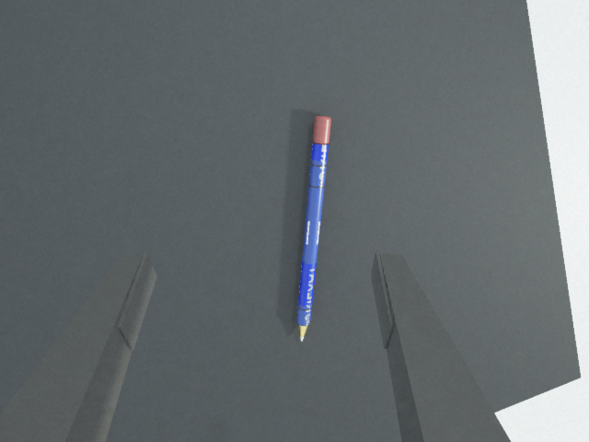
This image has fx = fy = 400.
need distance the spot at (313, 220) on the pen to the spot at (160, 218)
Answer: About 8.9 cm, straight-line.
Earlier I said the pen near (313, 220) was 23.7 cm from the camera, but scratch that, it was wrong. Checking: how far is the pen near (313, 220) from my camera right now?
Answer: That's 23.4 cm.
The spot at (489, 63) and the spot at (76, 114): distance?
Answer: 22.7 cm or so.
